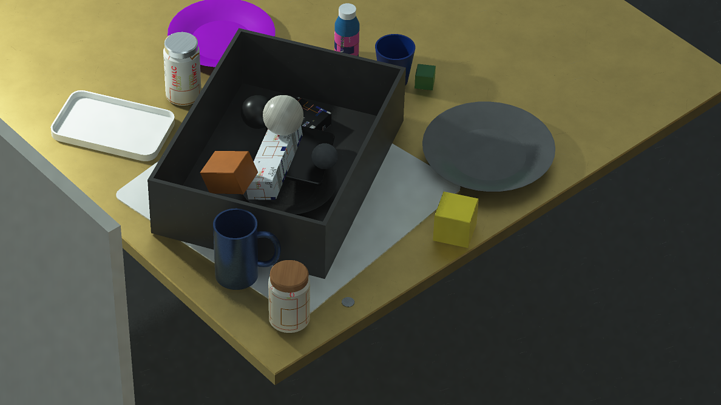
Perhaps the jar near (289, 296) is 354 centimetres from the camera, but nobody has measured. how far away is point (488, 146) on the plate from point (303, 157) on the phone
Straight line: 33 centimetres.
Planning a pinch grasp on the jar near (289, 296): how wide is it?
The jar near (289, 296): about 6 centimetres.
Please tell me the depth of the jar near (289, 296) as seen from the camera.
It's roughly 335 centimetres from the lens.
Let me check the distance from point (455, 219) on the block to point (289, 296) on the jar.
They're about 33 centimetres apart.
